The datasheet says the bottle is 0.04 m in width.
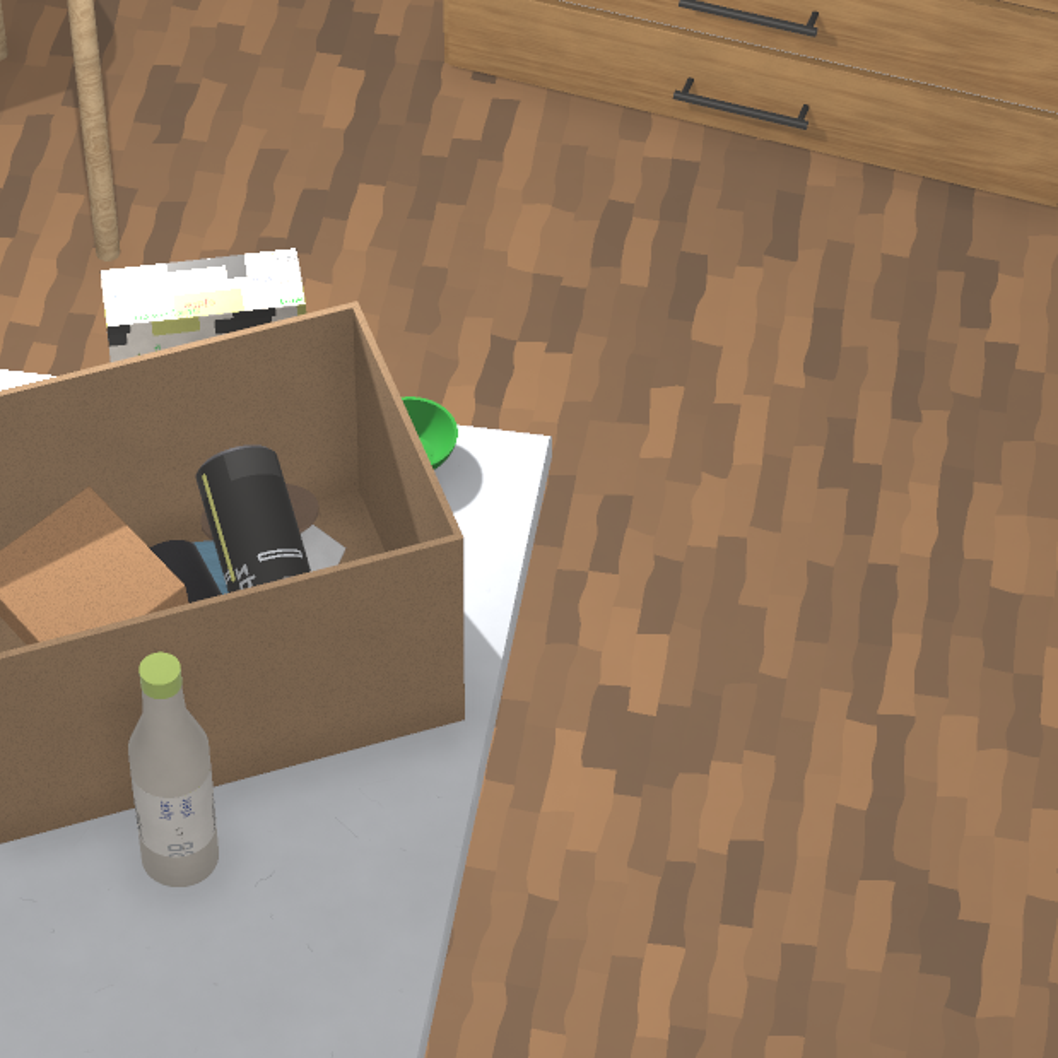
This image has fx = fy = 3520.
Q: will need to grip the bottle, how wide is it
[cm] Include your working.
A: Actual size = 4.0 cm (from the question)
No estimate is needed, so the answer is 4.0 cm.
